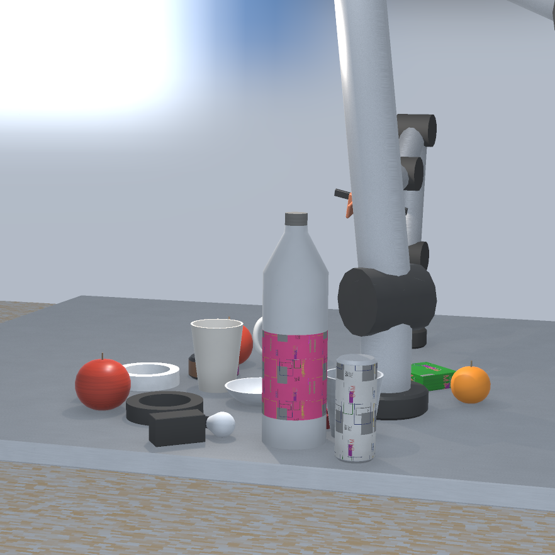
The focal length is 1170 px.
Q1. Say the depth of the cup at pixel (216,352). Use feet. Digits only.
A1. 6

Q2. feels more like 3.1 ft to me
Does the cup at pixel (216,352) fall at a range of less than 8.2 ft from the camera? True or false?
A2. true

